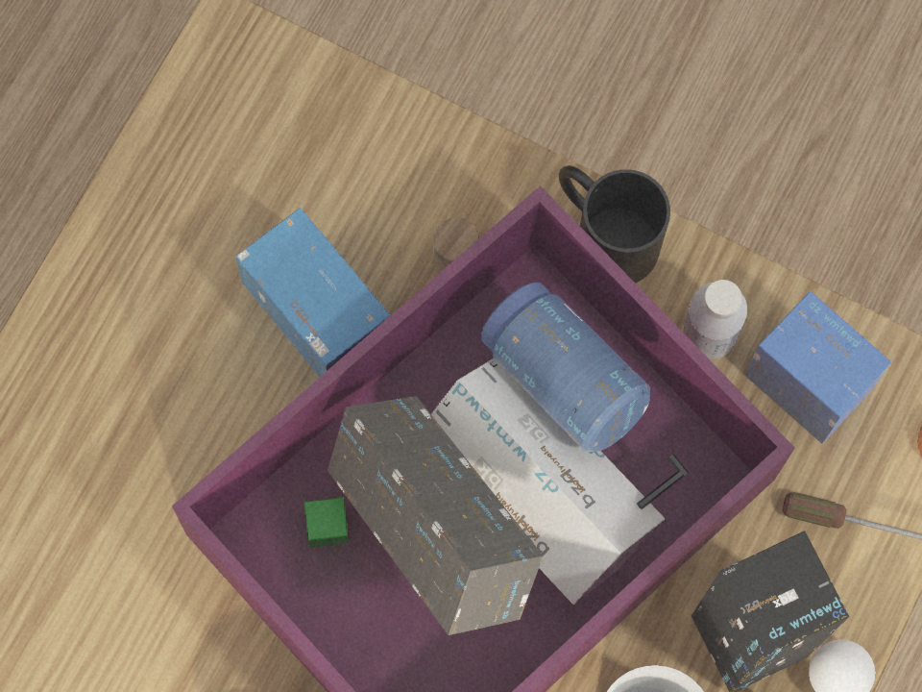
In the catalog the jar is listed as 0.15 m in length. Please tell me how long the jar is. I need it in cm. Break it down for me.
Real size = 15.0 cm, as given
So the length is 15.0 cm.
